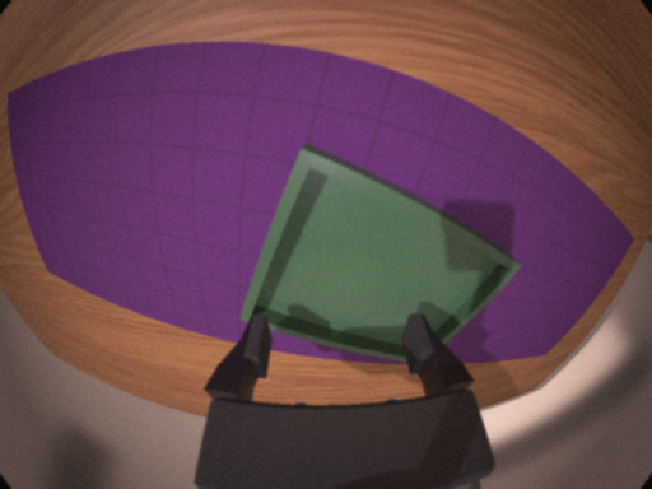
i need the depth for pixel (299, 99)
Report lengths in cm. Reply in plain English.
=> The distance between the lens and pixel (299, 99) is 9.3 centimetres.
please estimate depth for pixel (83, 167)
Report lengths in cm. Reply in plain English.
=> The range from the camera to pixel (83, 167) is 10.2 centimetres.
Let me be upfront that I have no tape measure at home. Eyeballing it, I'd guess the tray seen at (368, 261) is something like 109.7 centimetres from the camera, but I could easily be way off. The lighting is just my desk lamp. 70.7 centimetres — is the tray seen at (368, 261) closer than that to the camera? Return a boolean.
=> true
